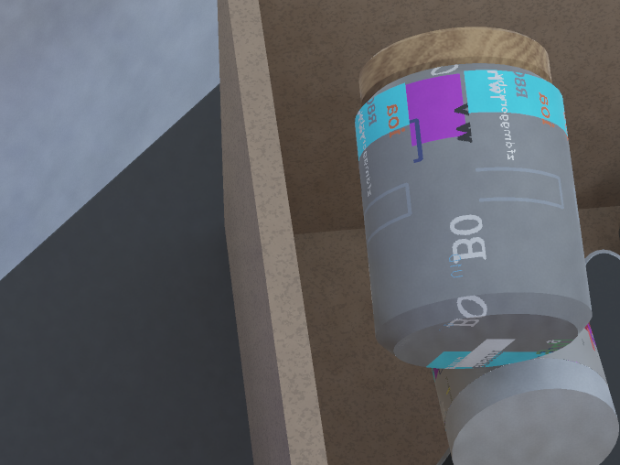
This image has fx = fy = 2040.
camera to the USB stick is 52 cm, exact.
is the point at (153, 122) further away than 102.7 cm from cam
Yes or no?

yes

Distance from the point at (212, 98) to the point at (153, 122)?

14.8 cm

